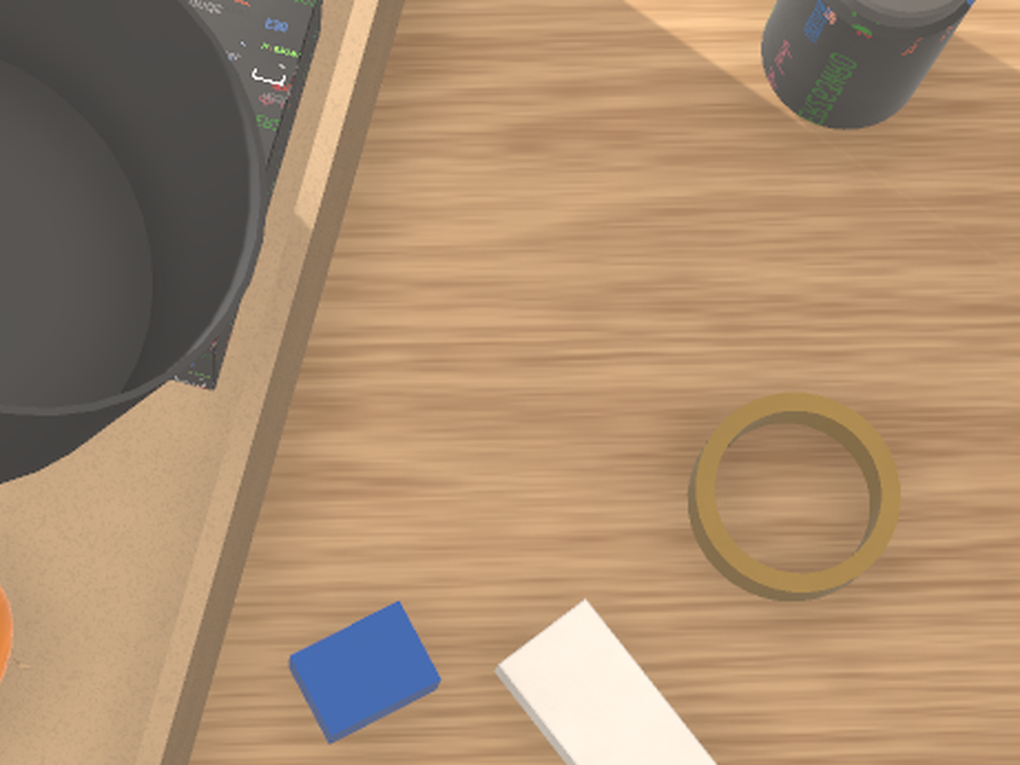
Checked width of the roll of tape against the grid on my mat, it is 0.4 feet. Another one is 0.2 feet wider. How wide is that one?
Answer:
0.6 feet
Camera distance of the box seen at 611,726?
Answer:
5.3 feet
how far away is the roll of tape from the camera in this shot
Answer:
5.4 feet
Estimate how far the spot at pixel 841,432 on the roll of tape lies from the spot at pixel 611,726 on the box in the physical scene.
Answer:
0.7 feet
